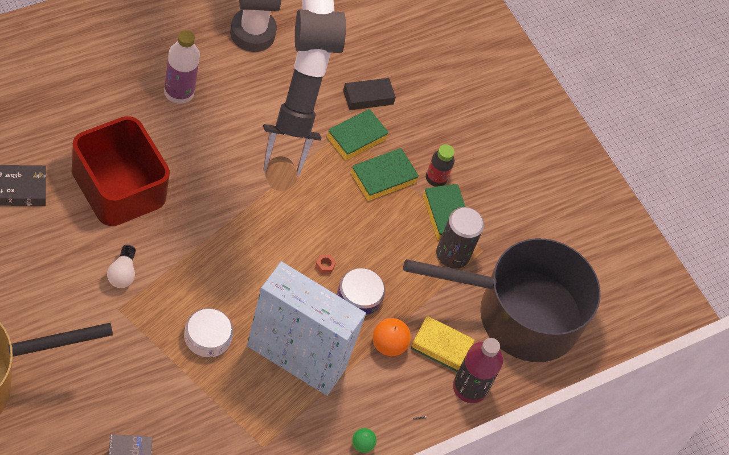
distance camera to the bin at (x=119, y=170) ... 3.14 metres
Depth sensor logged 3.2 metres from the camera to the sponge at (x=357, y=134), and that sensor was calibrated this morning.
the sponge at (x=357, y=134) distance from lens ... 3.2 metres
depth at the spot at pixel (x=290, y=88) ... 2.75 metres
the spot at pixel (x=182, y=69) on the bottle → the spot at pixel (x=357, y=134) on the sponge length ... 0.36 metres
